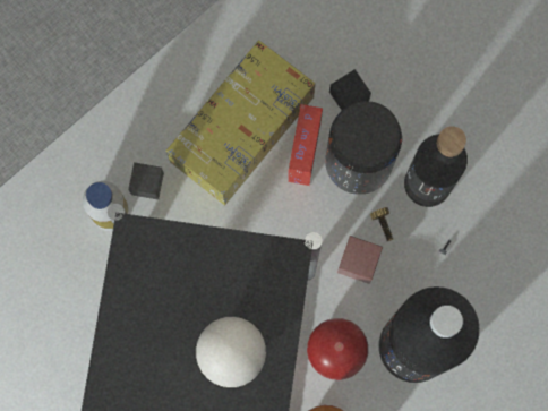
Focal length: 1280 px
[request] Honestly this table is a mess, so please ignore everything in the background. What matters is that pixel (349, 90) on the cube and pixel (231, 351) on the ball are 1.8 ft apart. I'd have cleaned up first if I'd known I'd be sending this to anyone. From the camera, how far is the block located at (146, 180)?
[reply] 6.1 ft.
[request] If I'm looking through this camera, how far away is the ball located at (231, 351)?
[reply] 4.9 ft.
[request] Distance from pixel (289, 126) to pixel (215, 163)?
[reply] 0.5 ft.
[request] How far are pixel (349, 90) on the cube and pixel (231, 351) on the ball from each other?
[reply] 1.8 ft.
